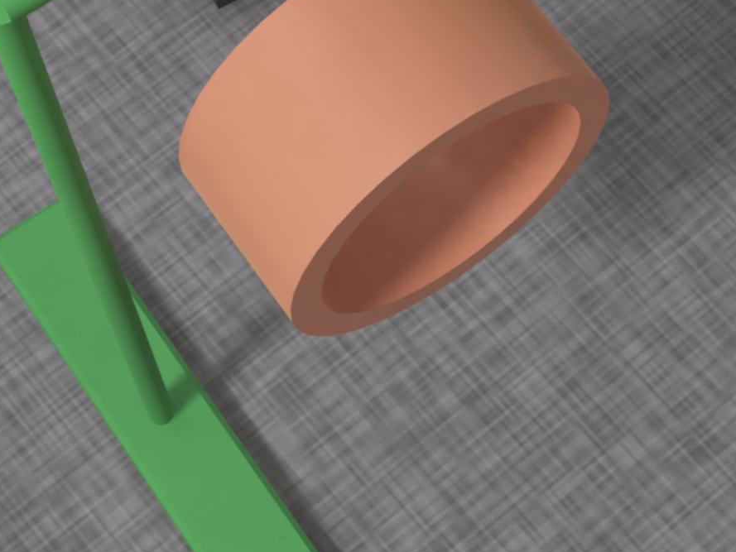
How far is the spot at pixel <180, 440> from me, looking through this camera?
Approximately 24.9 inches.
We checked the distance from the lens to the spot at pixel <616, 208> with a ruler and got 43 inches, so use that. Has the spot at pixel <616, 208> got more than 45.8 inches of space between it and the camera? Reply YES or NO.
NO
